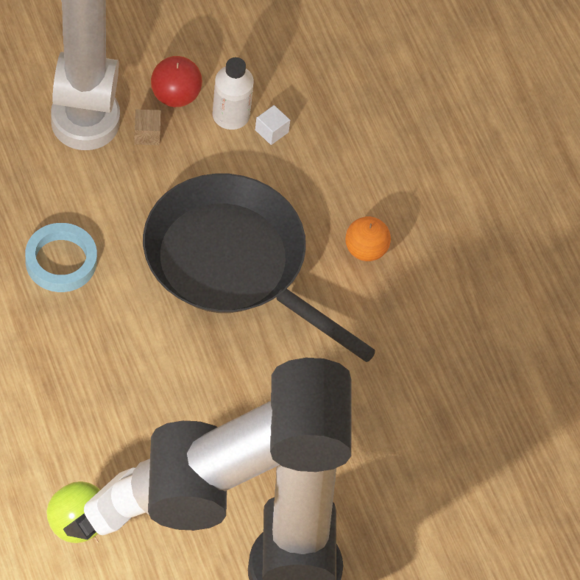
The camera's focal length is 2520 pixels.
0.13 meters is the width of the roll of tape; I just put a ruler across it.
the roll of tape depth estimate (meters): 4.57
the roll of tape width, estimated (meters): 0.13
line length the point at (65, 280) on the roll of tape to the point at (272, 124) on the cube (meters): 0.51
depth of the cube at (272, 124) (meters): 4.73
